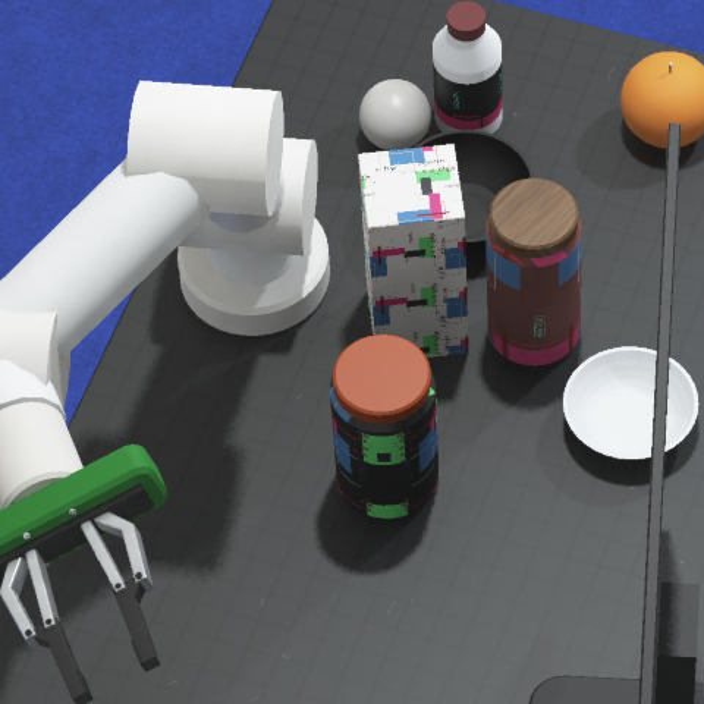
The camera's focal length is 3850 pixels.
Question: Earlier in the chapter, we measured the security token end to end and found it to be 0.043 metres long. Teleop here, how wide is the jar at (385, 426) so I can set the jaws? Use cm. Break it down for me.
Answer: Depth ≈ 279.0 cm
Opposite edges: (333, 429), (436, 423)
Size in pixels = √((436 − 333)² + (429 − 423)²) = 103 px
Actual size = depth × size in pixels ÷ focal length = 279.0 × 103 ÷ 3850 = 7.5 cm
